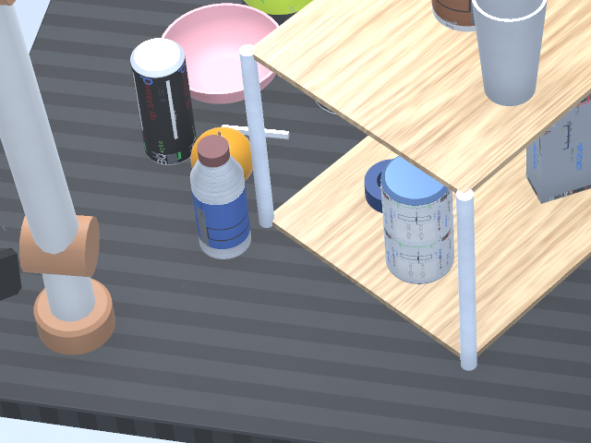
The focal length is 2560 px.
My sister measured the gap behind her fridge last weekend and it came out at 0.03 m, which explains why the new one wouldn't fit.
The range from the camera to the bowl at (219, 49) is 2.66 m.
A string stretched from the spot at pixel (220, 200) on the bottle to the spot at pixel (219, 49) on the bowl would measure 0.29 m.
